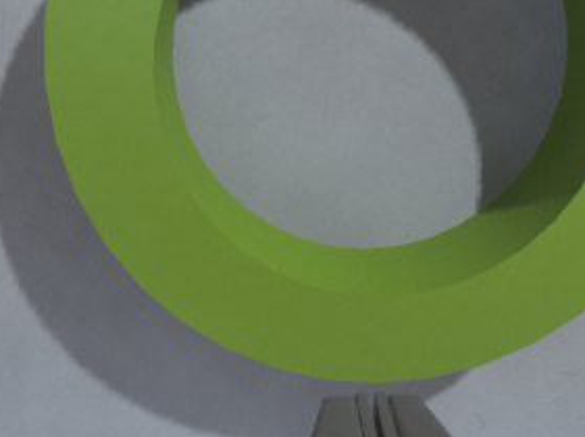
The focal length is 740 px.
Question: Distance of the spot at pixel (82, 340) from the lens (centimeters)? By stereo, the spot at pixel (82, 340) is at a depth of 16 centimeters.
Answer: 16

